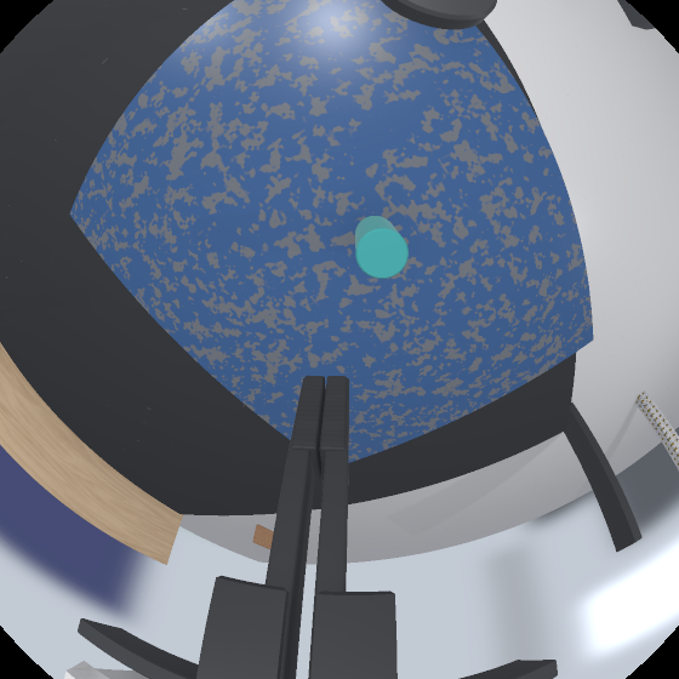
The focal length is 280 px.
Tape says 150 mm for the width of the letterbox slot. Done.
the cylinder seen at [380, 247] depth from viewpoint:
142 mm.
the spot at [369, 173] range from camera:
165 mm.
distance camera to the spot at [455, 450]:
335 mm.
